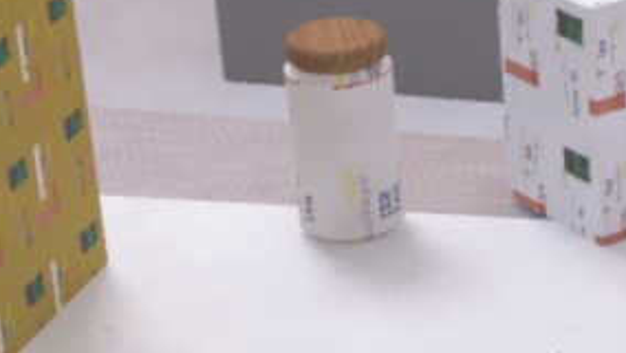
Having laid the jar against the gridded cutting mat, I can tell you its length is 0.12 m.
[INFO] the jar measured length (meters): 0.12
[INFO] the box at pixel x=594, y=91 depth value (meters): 1.53
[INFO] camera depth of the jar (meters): 1.56
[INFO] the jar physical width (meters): 0.05
